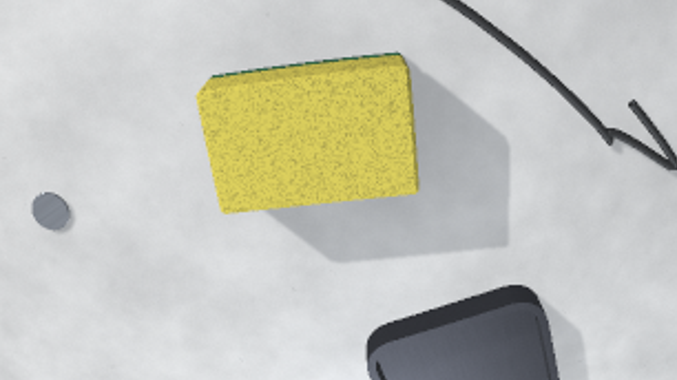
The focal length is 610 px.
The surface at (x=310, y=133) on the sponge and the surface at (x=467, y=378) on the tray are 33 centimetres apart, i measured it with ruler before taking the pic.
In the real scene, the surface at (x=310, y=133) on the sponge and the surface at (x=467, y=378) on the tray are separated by 33 centimetres, point to point.
